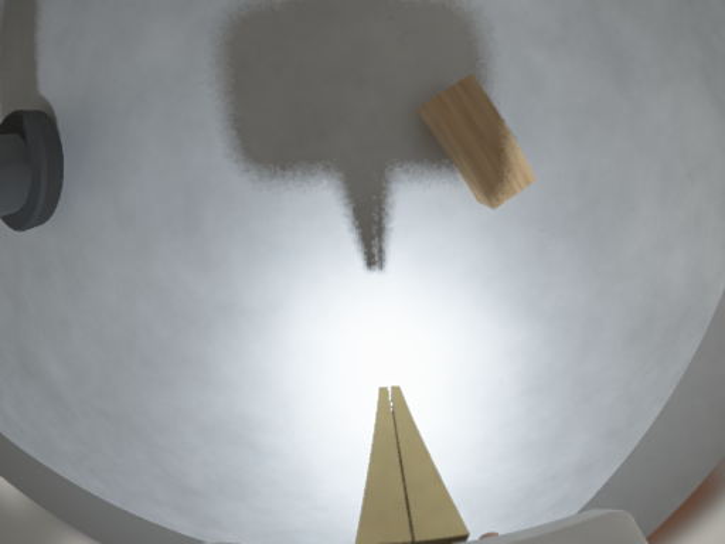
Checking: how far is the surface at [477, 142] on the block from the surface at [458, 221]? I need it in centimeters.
4.9
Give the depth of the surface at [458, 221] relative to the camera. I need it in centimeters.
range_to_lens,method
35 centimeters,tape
35
